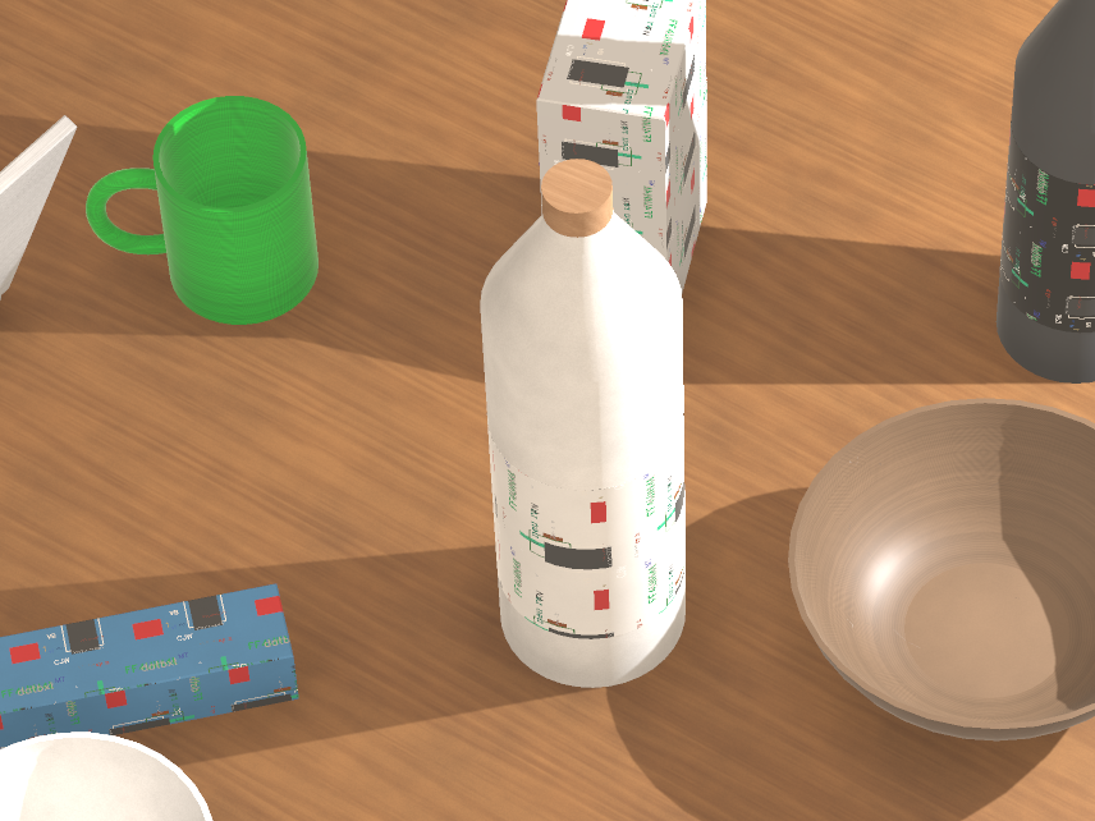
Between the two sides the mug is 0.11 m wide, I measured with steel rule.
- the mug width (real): 0.11 m
